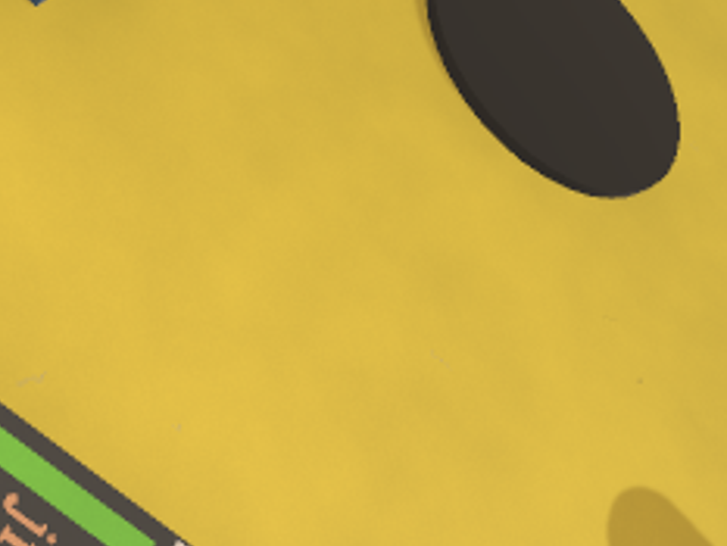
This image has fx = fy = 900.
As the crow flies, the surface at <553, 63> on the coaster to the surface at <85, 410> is 0.197 m.
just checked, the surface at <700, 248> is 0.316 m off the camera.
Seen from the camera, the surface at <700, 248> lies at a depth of 0.316 m.
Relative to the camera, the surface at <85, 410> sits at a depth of 0.17 m.
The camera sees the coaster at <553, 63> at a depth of 0.304 m.
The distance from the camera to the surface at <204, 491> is 0.179 m.
